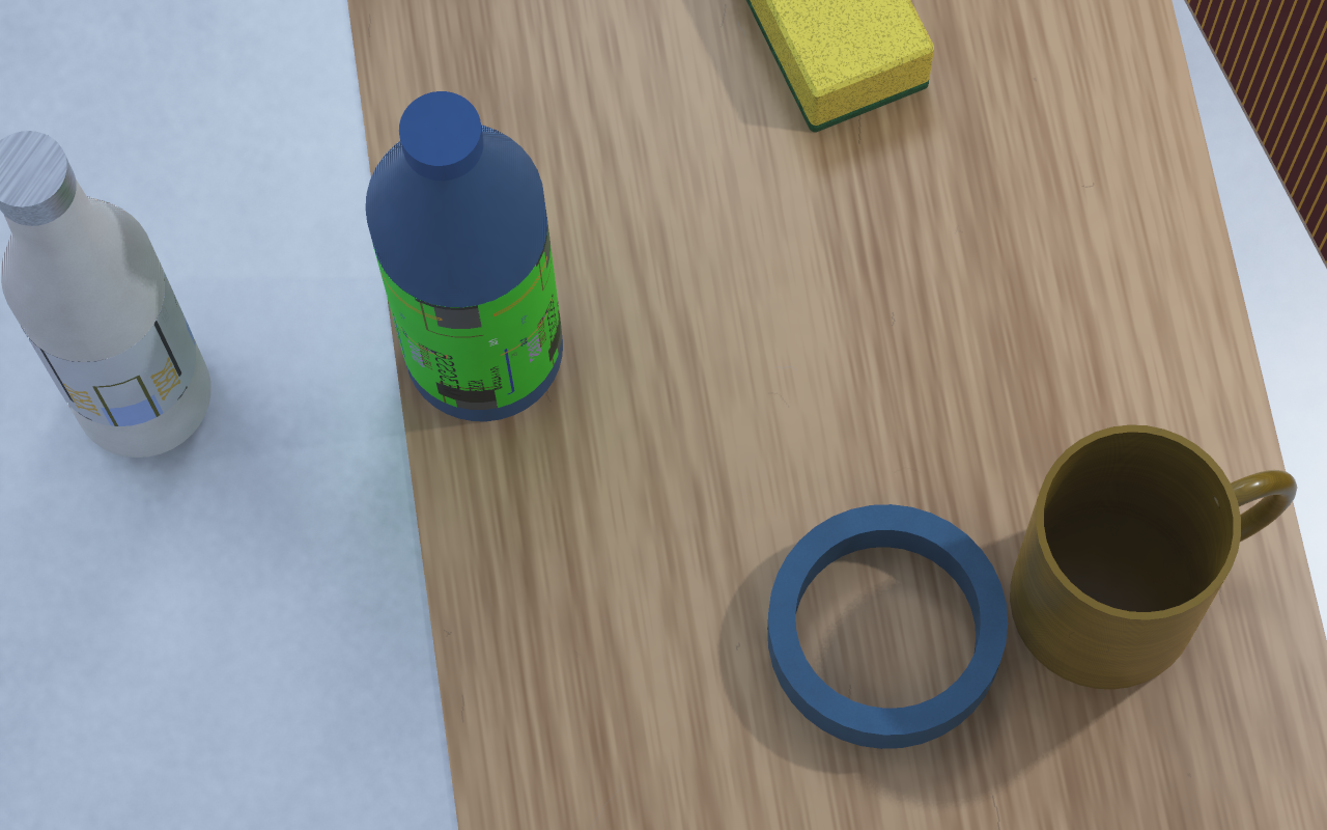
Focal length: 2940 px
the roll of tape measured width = 0.097 m
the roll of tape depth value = 1.223 m
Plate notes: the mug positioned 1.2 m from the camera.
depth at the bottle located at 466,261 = 1.08 m
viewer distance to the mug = 1.2 m
